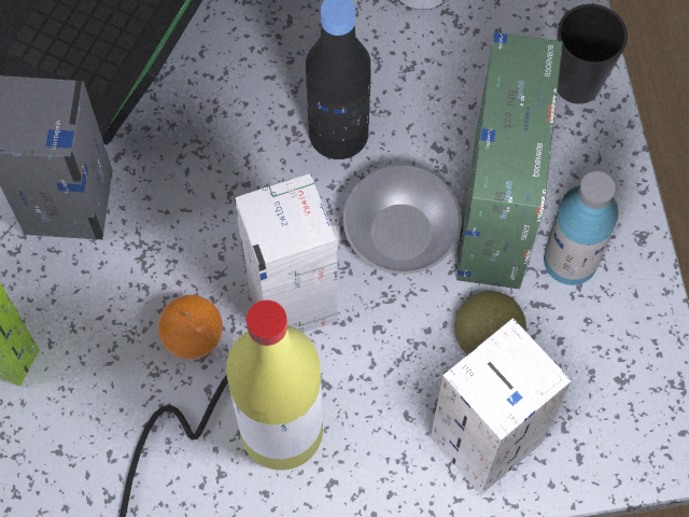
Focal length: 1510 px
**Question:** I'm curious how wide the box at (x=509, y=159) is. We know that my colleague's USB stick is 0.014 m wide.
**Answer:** 0.06 m

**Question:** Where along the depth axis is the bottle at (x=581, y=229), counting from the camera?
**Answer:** 1.33 m

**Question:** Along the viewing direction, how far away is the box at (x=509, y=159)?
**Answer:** 1.28 m

